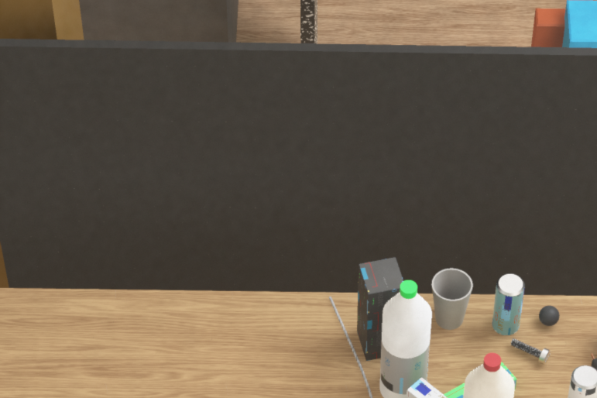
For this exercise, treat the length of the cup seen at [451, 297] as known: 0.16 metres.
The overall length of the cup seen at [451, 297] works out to 0.16 metres.
